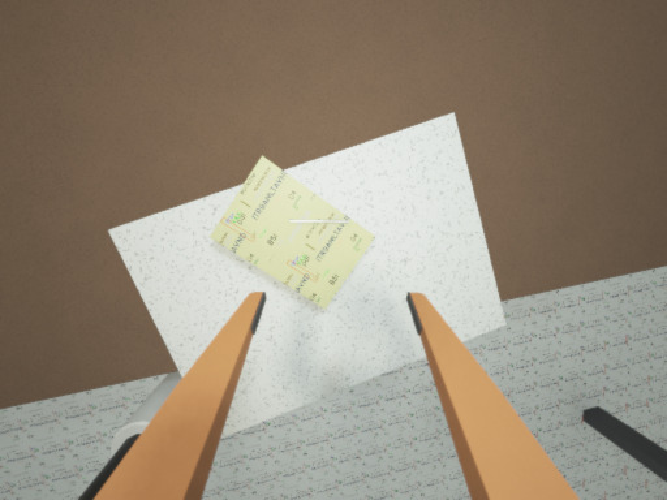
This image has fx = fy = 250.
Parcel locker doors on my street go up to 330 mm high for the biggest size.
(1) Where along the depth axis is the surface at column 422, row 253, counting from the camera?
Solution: 398 mm.
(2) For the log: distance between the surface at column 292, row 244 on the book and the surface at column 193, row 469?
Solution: 274 mm.
